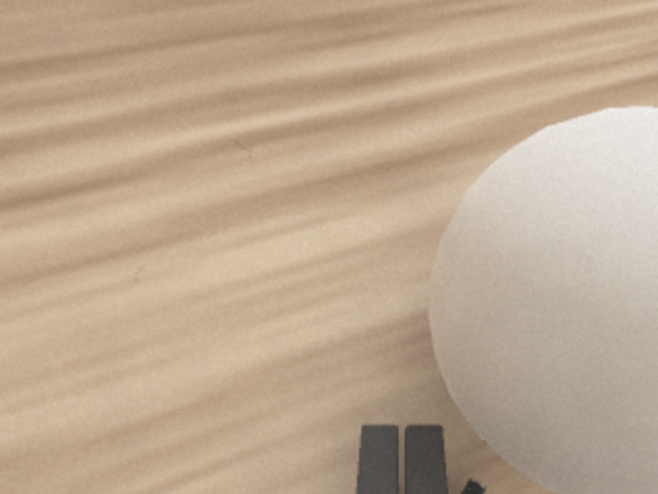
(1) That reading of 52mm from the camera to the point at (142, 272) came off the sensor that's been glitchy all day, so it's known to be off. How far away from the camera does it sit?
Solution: 110mm
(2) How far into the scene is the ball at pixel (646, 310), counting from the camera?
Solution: 66mm
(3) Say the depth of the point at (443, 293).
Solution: 89mm
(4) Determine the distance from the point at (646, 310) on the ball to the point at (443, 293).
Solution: 30mm
